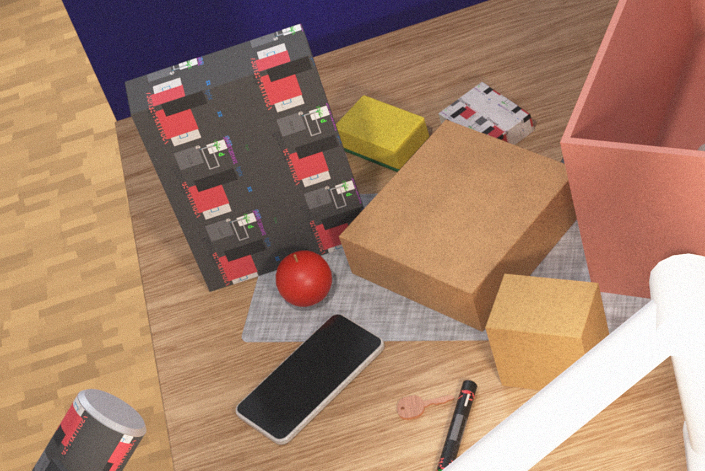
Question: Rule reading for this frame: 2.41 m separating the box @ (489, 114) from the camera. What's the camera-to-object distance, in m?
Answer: 2.41 m

